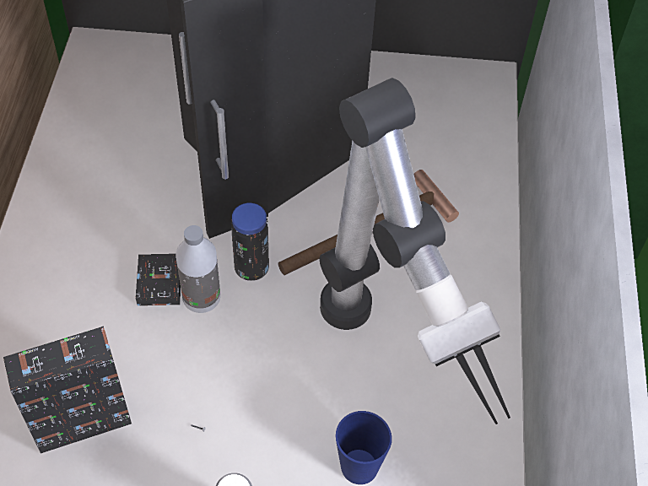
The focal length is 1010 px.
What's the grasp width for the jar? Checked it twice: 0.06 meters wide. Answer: 0.06 meters
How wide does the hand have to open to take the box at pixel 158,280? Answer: approx. 0.07 meters
